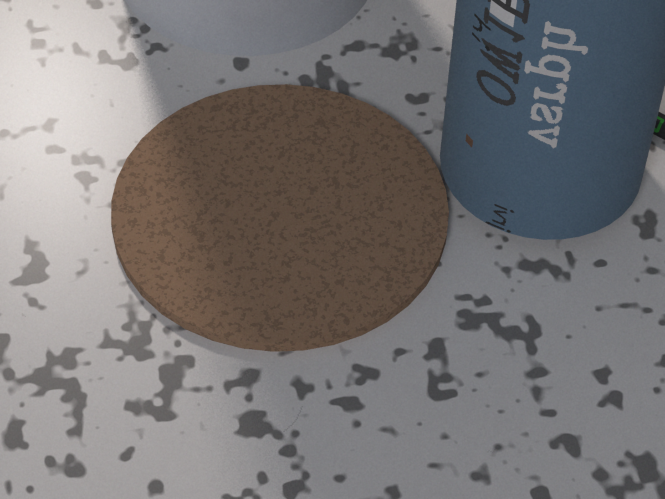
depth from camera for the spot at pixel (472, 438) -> 491 mm.
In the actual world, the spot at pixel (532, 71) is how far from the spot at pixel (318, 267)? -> 89 mm.
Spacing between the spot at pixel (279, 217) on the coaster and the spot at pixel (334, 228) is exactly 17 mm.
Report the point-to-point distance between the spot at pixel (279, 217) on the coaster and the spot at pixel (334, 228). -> 17 mm.
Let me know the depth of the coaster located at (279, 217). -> 544 mm.
